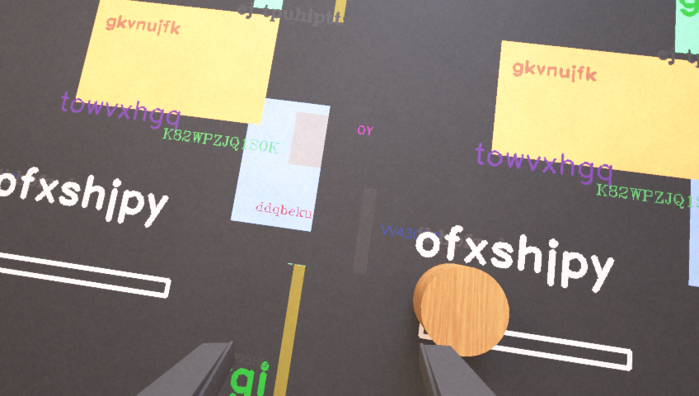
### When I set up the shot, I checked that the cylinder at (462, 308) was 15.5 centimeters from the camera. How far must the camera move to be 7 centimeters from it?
It works out to 8.5 centimeters.

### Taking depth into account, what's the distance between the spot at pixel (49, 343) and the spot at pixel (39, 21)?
It comes to 18.6 centimeters.

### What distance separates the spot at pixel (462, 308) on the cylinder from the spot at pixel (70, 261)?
Straight line: 20.4 centimeters.

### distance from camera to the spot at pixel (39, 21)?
Depth: 21 centimeters.

